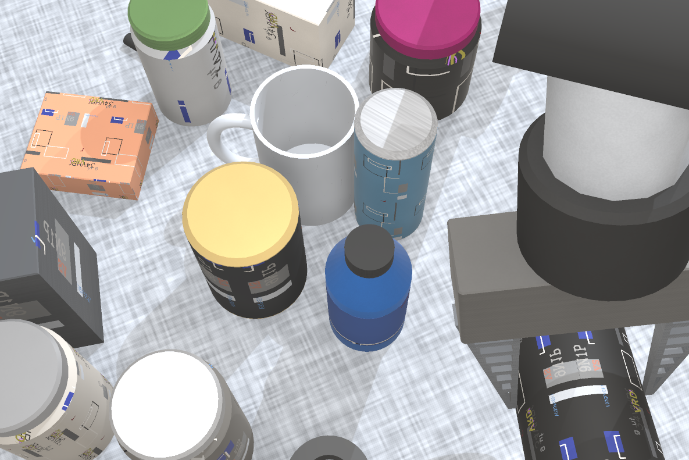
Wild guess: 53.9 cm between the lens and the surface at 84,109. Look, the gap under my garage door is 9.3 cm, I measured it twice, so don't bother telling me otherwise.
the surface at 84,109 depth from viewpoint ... 65.4 cm.
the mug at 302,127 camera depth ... 64.3 cm.
